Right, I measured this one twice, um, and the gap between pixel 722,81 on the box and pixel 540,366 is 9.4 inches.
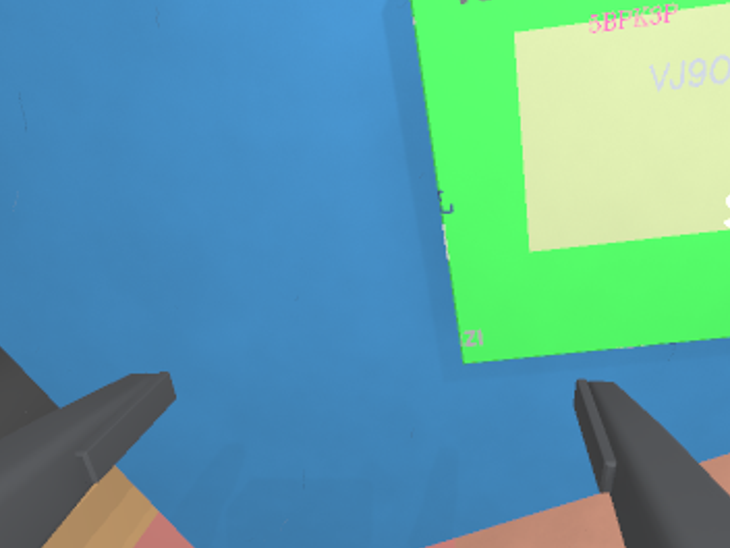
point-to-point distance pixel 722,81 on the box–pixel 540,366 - 9.4 inches
